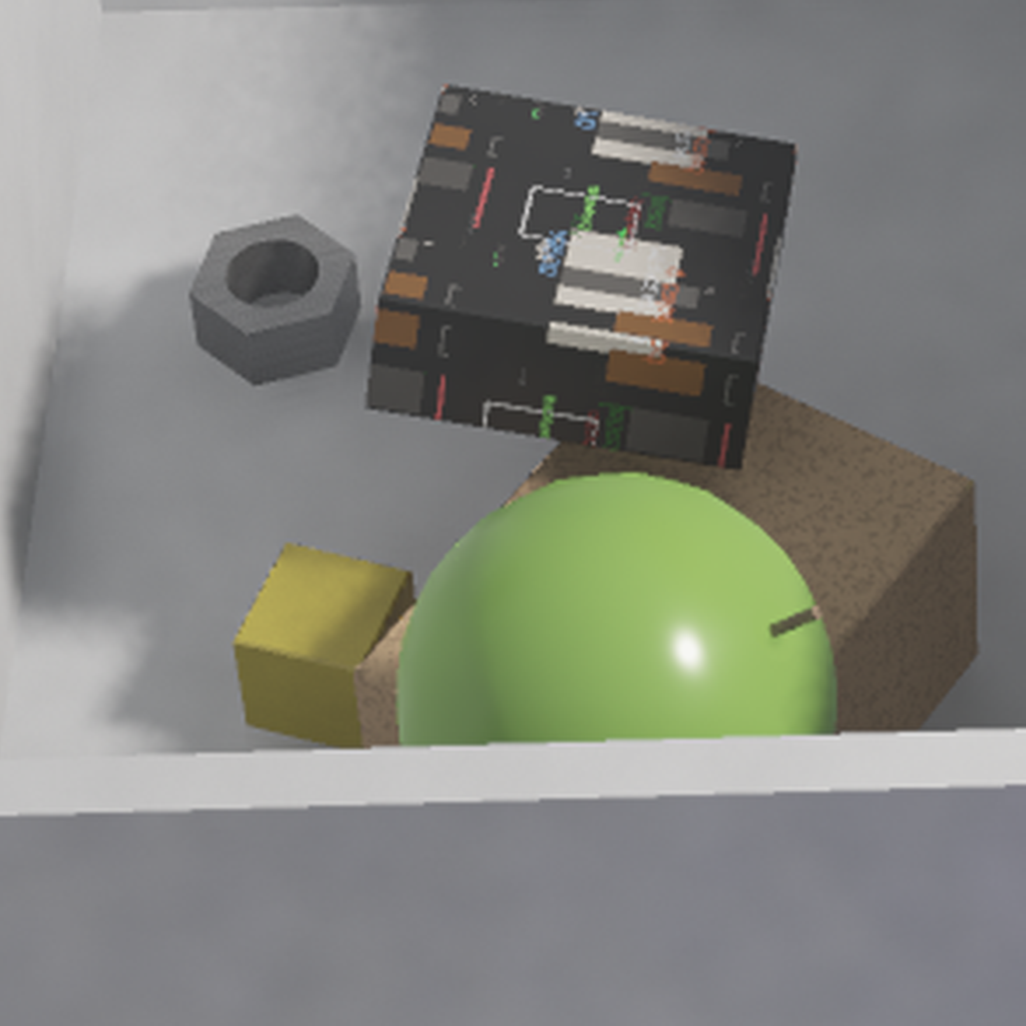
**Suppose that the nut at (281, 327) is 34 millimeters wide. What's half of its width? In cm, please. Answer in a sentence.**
That would be 1.7 centimeters.

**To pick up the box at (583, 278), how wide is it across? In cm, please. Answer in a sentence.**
The physical width of the box at (583, 278) comes out to 7.1 centimeters.

